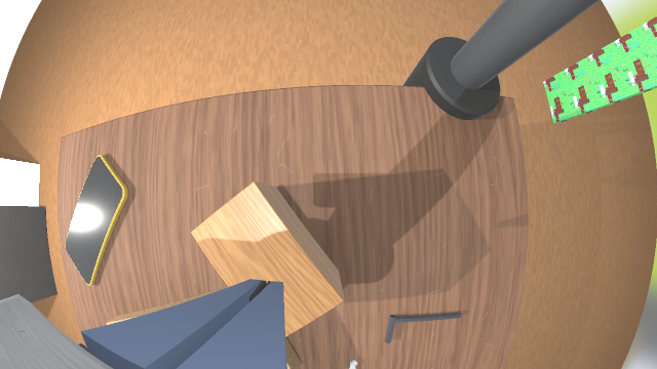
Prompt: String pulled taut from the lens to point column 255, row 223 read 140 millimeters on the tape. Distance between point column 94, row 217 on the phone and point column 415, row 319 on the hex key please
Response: 375 millimeters.

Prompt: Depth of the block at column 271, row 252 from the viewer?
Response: 139 millimeters.

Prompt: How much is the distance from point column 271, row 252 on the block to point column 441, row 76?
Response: 210 millimeters.

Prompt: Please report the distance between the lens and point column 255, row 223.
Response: 140 millimeters.

